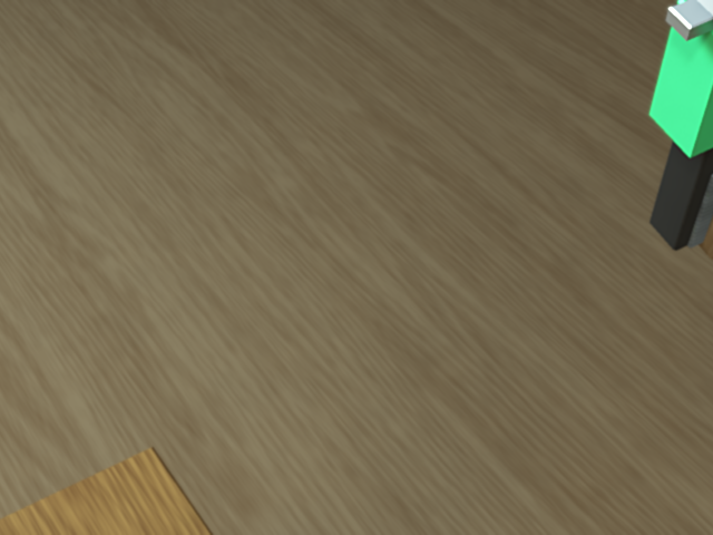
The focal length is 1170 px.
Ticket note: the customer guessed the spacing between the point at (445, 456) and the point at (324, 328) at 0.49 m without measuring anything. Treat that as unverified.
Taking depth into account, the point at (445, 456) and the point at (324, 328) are 0.3 m apart.
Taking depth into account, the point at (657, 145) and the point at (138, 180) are 0.94 m apart.
